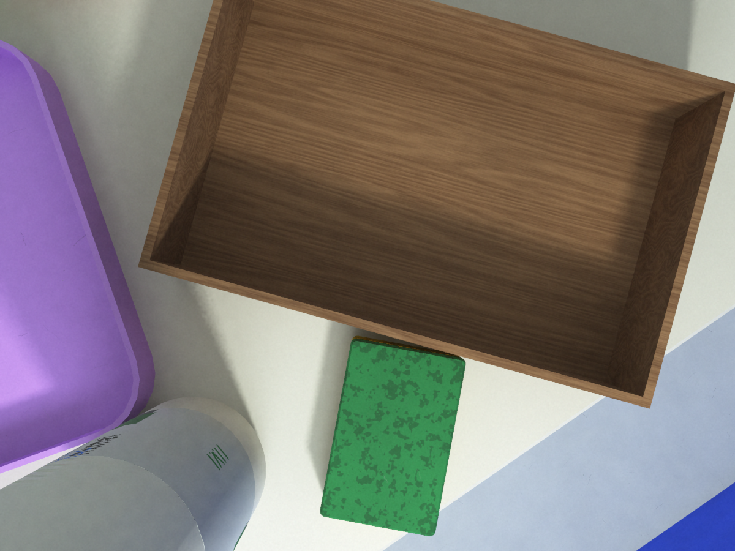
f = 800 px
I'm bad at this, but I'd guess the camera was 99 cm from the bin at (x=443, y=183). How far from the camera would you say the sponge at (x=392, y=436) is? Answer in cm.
38.1 centimetres
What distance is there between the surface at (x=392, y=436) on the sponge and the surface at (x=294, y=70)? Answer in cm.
19.2 centimetres
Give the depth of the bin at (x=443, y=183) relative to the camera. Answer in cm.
41.1 centimetres
